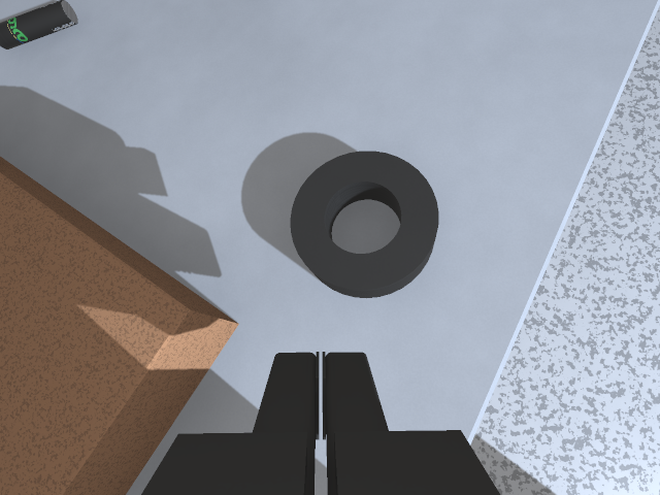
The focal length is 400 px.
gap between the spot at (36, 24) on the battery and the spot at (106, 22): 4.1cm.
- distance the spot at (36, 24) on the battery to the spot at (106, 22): 4.1cm
